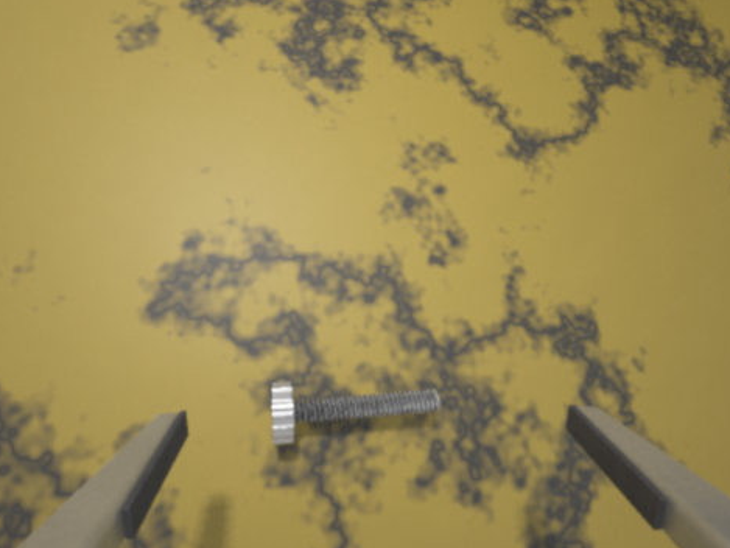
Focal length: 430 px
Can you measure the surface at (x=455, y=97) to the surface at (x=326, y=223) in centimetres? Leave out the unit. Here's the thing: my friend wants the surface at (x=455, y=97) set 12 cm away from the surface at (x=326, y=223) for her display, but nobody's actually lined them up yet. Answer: 9.1
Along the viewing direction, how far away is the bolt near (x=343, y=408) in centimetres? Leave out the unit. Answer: 13.9
